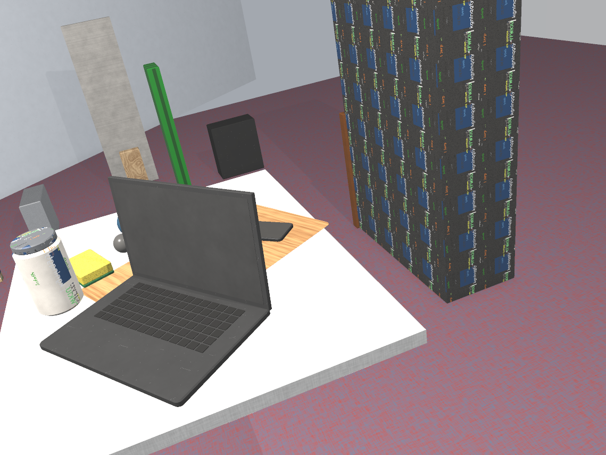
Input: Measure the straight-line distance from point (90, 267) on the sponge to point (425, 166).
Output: 127.3 cm.
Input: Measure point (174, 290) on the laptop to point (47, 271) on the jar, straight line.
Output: 22.7 cm.
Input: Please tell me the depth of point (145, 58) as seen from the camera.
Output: 504.6 cm.
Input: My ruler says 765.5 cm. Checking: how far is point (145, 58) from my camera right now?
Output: 765.5 cm.
